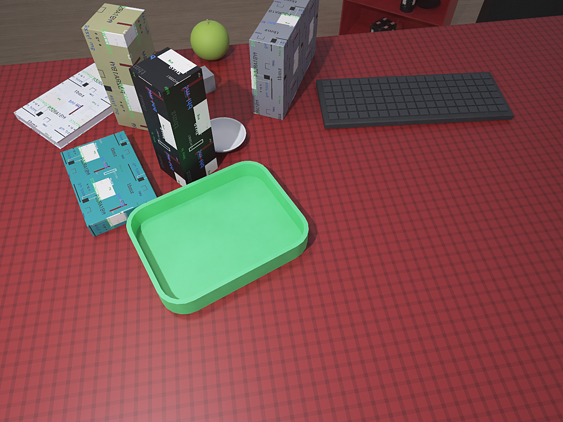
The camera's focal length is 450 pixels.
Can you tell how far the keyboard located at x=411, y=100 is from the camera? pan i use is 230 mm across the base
858 mm
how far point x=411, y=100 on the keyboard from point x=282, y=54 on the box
280 mm
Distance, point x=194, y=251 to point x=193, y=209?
78 mm
